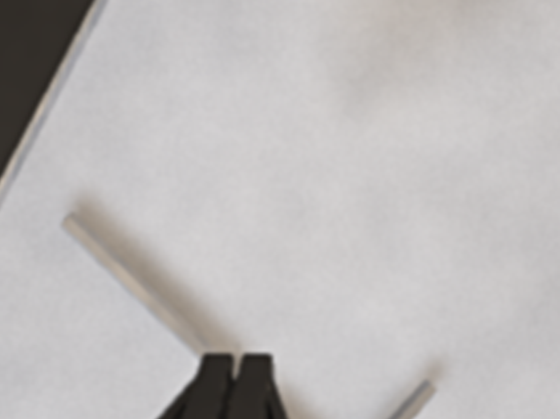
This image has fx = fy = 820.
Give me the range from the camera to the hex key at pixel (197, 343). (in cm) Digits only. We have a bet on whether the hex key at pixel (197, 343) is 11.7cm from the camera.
17

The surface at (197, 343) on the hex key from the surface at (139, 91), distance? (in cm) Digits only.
5.3

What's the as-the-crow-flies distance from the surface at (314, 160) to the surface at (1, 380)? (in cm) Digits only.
7.6

